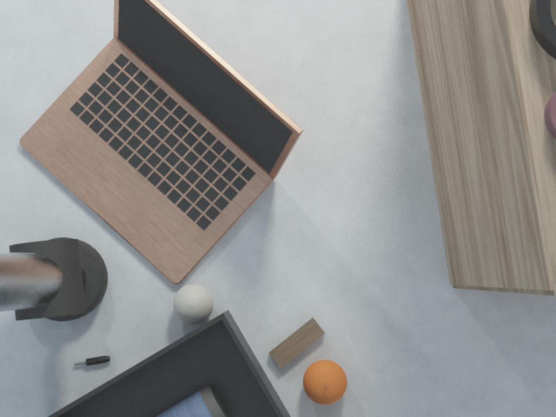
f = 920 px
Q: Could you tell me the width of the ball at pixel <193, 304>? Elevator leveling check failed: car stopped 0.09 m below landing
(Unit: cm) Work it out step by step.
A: Distance ≈ 127.6 cm
Edges: (173, 304), (213, 304)
Size in the image = 213 - 173 = 40 px
True size = distance * size in the image / focal length = 127.6 * 40 / 920 = 5.5 cm
